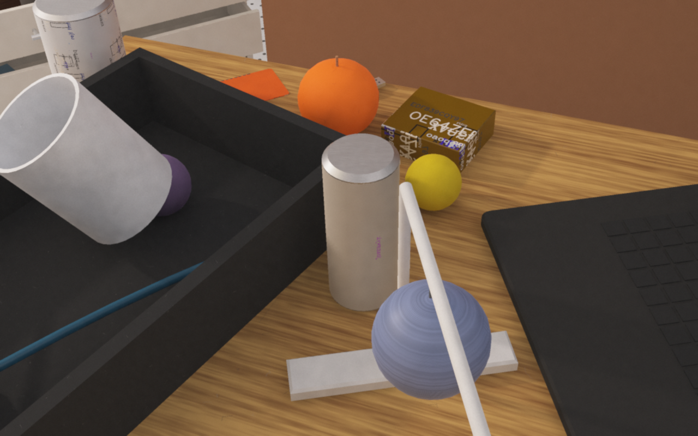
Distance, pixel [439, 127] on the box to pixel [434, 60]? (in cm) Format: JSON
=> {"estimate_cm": 52.1}
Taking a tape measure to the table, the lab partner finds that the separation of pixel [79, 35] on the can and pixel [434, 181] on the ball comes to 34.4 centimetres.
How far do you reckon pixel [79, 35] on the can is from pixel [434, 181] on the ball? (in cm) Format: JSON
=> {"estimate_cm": 34.4}
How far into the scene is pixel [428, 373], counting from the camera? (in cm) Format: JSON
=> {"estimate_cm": 43.4}
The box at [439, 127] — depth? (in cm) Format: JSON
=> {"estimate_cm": 74.8}
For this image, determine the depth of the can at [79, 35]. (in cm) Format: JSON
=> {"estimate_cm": 76.3}
